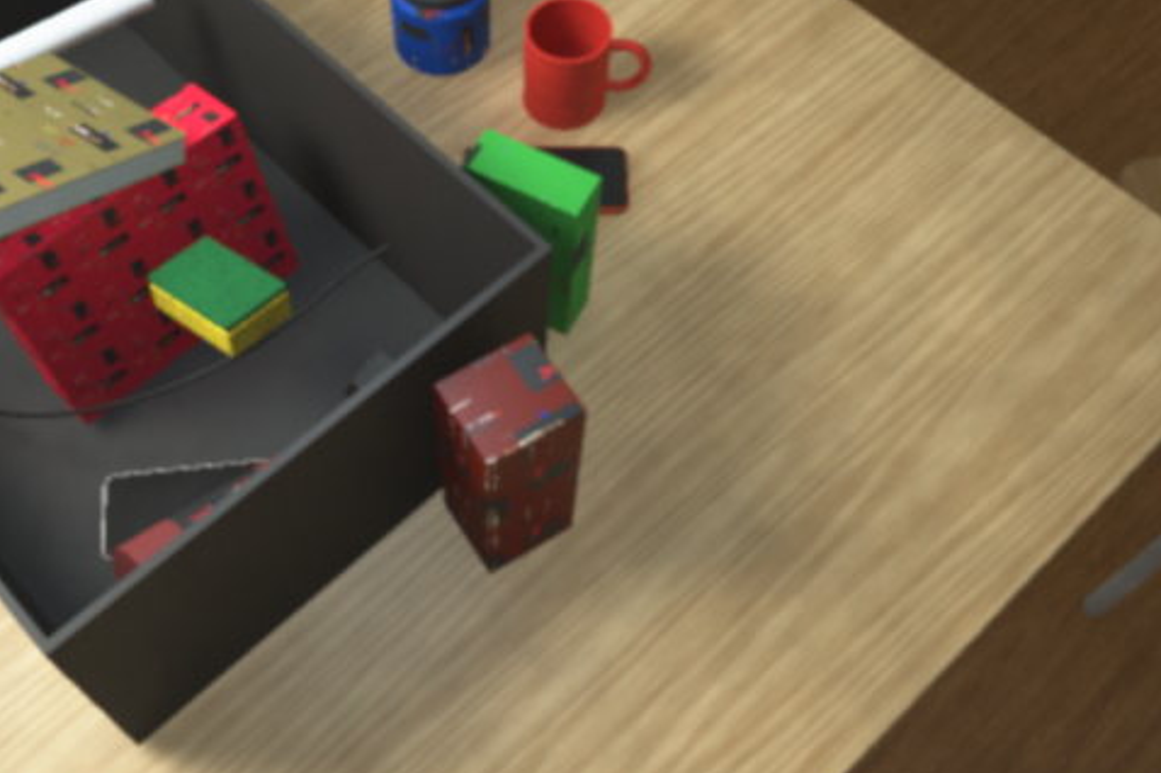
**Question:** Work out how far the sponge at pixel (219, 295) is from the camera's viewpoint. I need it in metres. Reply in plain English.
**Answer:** Estimated at 0.905 meters.

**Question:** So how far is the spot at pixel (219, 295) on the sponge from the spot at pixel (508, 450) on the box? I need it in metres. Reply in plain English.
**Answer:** About 0.235 meters.

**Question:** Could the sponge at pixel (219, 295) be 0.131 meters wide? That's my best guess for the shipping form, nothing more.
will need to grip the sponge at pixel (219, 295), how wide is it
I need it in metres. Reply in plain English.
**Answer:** Maybe 0.062 meters.

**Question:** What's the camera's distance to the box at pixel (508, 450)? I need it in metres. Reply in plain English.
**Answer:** Looks like 0.823 meters.

